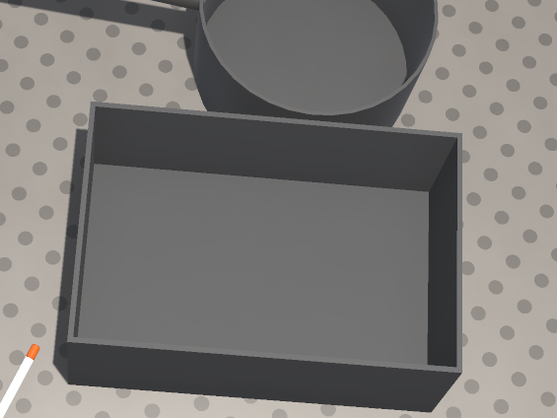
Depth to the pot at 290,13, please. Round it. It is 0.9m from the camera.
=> 0.9m
